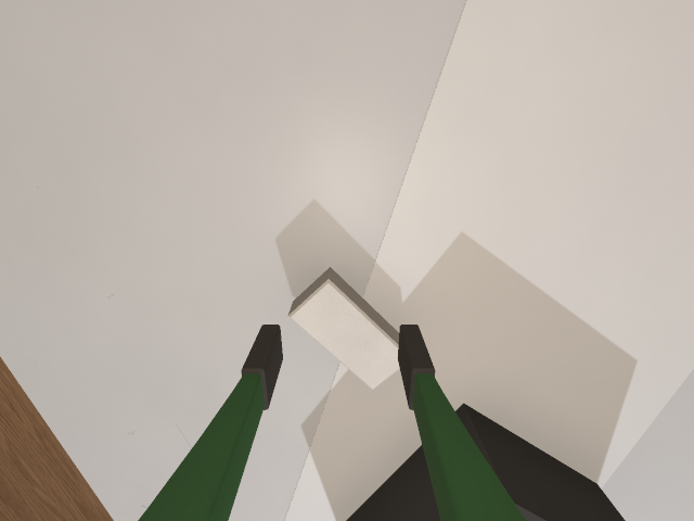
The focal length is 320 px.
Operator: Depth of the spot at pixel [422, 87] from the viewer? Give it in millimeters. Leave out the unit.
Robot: 148
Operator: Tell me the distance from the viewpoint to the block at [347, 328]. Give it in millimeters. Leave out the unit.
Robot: 165
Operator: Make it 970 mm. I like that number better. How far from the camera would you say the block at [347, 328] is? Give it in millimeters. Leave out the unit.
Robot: 165
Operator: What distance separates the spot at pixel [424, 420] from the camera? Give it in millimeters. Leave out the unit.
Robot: 75
